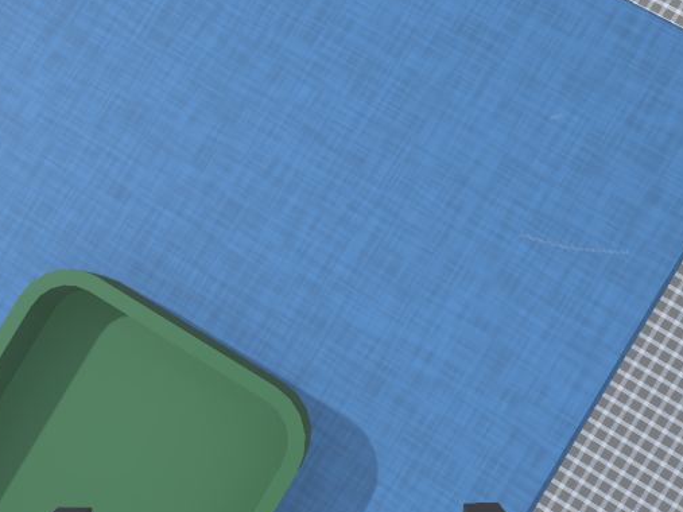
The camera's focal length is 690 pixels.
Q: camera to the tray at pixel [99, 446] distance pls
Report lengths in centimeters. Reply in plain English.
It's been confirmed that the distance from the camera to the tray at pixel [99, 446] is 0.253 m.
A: The tray at pixel [99, 446] is at a depth of 25.3 cm.
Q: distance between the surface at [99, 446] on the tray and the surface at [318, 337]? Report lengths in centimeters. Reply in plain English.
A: The straight-line distance between the surface at [99, 446] on the tray and the surface at [318, 337] is 9.2 cm.
